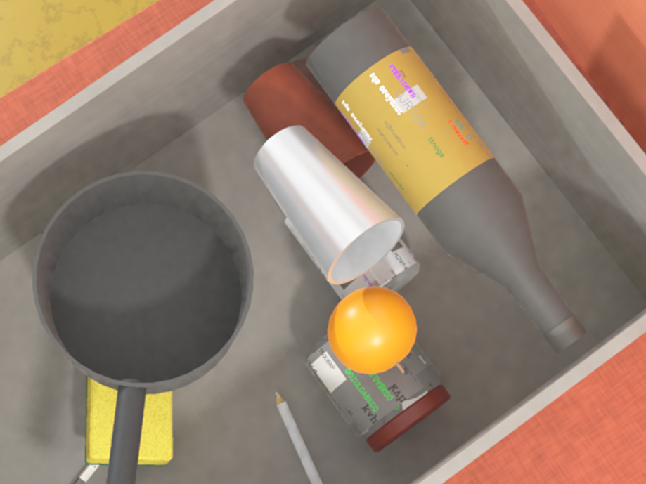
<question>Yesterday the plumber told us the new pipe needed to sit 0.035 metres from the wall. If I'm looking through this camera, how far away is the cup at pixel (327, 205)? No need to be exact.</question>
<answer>It's roughly 1.03 metres from the lens.</answer>
